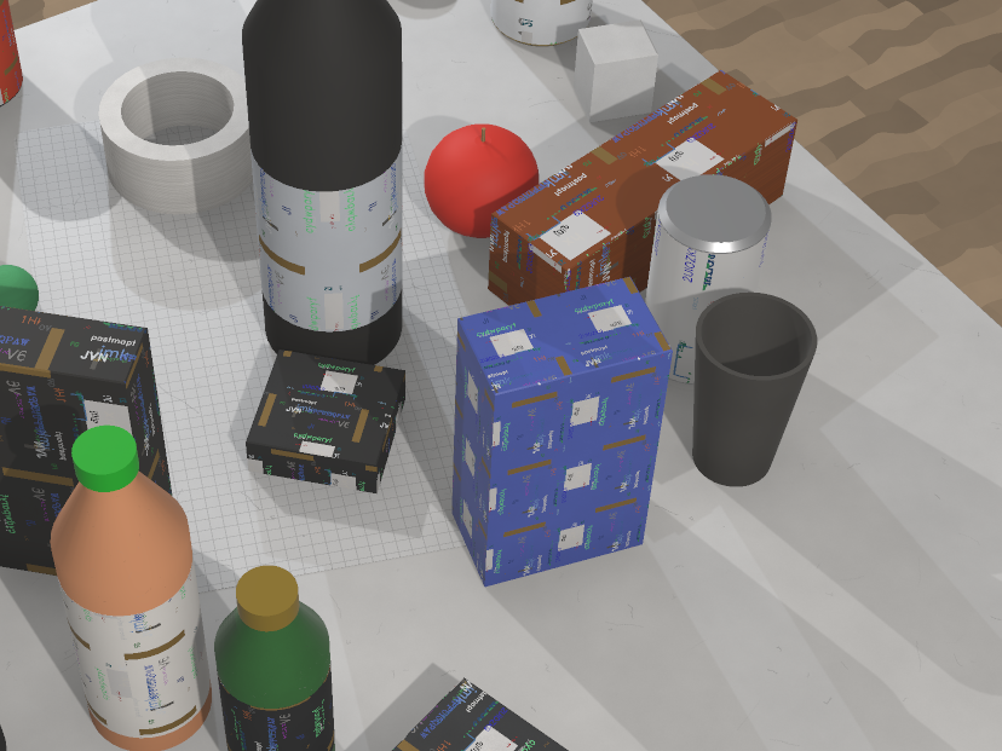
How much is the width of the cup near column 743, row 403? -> 2.3 in
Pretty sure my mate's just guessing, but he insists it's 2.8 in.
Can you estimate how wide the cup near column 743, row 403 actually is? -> 2.3 in
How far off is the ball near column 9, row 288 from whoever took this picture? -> 48.2 in
